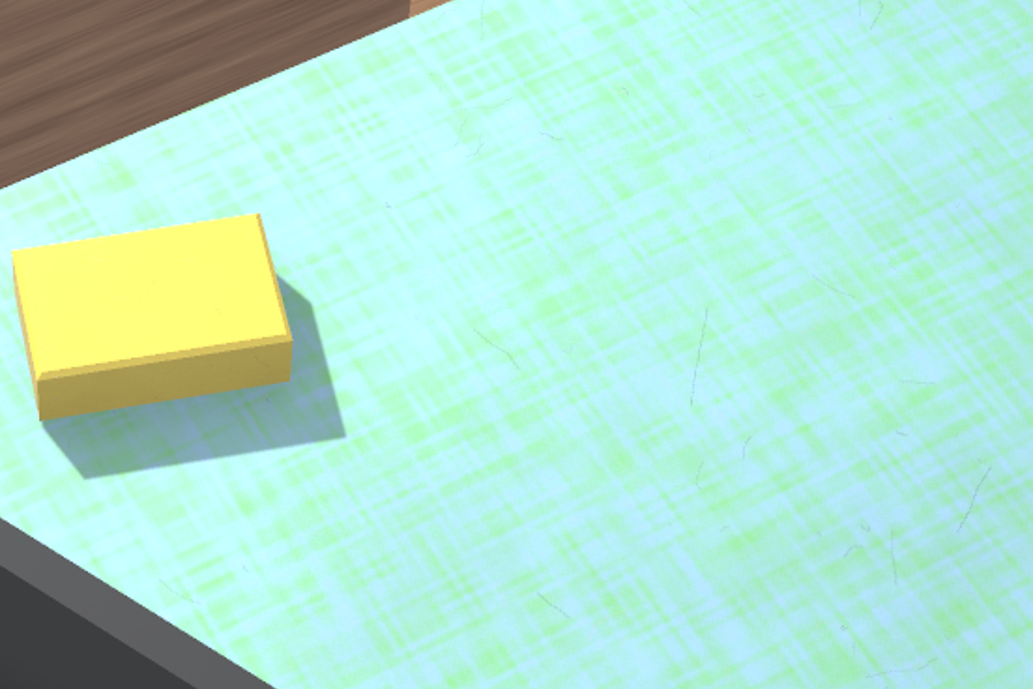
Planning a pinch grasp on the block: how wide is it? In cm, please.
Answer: 4 cm
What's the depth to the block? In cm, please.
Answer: 65 cm
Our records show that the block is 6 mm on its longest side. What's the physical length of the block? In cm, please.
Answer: About 6 cm, going by the photo. Is 6 mm a typo?
